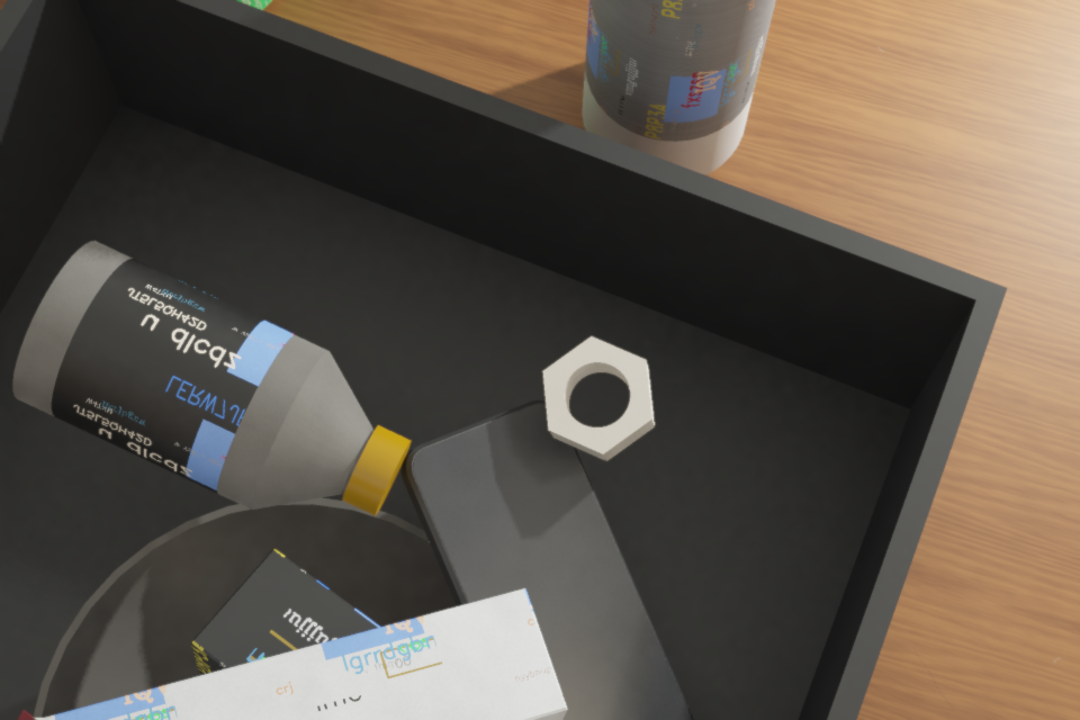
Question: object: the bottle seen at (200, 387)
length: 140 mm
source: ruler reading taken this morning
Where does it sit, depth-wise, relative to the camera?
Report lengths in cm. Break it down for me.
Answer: Actual size = 14.0 cm (given)
Opposite edges: (37, 311), (393, 479)
Size in the image = sqrt((393 - 37)**2 + (479 - 311)**2) = 394 px
Focal length ~ 1750 px
Distance = focal length * actual size / size in the image = 1750 * 14.0 / 394 = 62.2 cm
